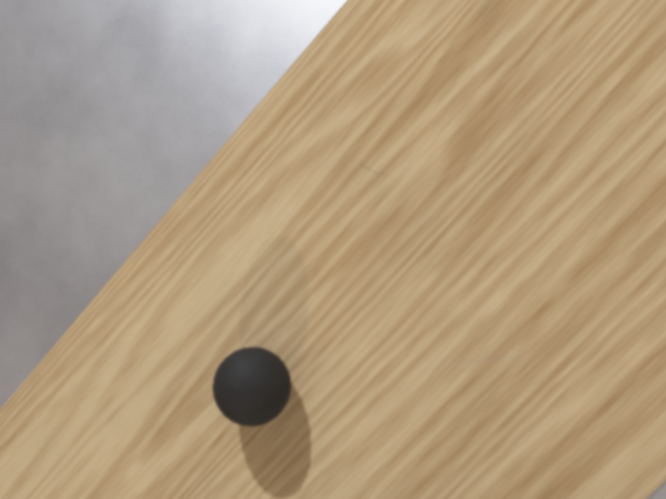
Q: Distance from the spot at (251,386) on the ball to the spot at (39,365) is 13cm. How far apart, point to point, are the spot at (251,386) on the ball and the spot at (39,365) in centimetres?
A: From what you told me, 13cm.
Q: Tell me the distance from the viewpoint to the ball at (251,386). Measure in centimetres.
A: 21cm.
